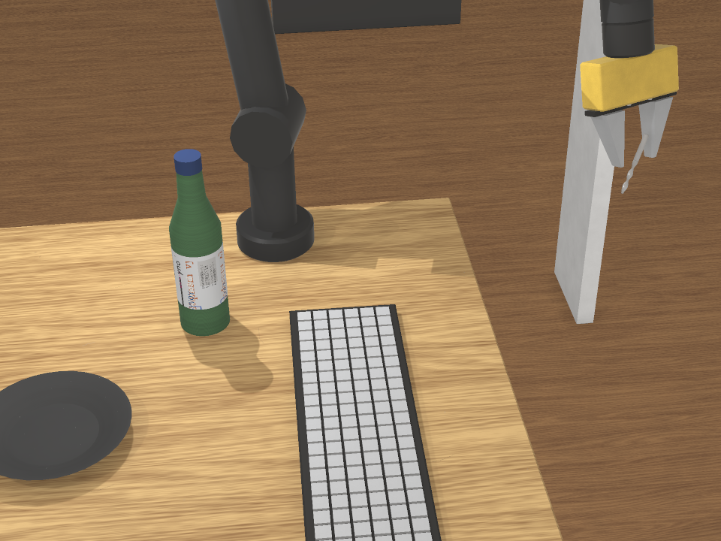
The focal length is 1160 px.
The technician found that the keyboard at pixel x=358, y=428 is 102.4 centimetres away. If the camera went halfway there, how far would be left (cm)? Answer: 51.2 centimetres
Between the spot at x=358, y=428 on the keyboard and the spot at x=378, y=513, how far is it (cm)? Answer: about 10.3 centimetres
